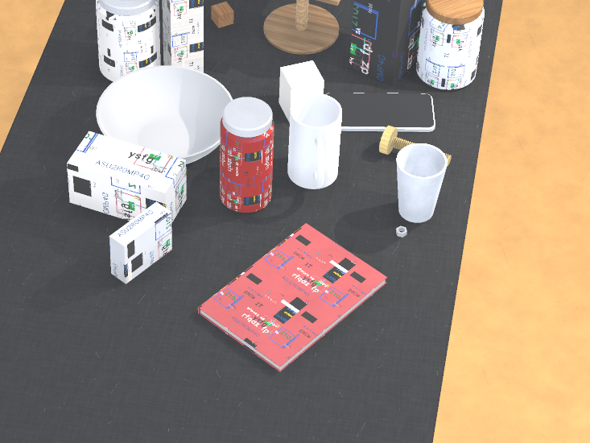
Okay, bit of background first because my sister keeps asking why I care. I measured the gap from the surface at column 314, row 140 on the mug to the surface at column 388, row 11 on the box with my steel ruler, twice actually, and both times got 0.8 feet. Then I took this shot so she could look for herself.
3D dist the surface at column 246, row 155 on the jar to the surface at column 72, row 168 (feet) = 0.8
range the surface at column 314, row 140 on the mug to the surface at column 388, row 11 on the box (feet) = 0.8
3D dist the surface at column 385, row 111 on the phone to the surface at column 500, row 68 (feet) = 4.2
